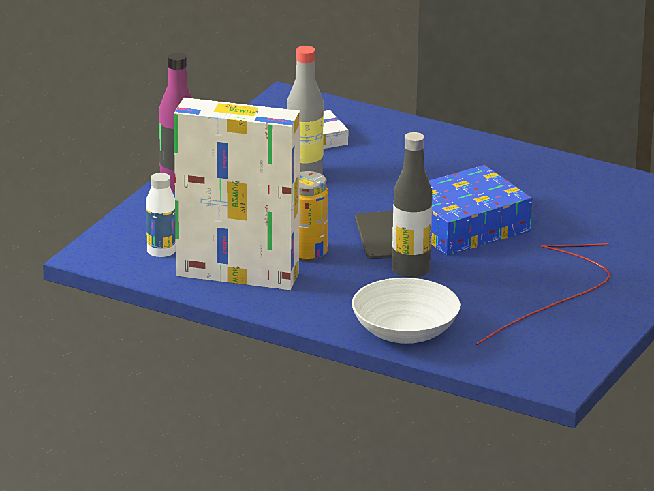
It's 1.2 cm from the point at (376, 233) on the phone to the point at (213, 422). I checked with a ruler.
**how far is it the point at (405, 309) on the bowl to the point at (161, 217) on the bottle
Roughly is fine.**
0.4 m

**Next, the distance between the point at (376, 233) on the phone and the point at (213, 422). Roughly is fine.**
It looks closer to 1.2 m, so I'd double-check that 1.2 cm.

